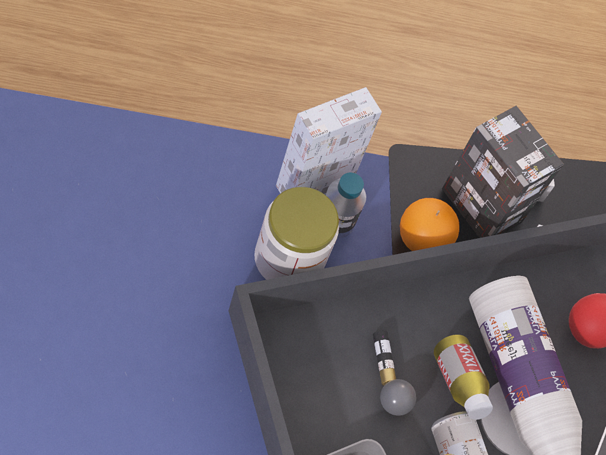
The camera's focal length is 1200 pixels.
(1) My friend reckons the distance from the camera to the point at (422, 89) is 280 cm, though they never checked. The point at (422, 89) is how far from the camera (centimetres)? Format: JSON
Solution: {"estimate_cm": 245}
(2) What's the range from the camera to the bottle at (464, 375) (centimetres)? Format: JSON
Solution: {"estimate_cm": 141}
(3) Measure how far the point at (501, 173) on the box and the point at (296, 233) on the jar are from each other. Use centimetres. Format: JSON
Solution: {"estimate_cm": 26}
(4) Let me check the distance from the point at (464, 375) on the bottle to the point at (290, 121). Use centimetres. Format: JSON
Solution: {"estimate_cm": 105}
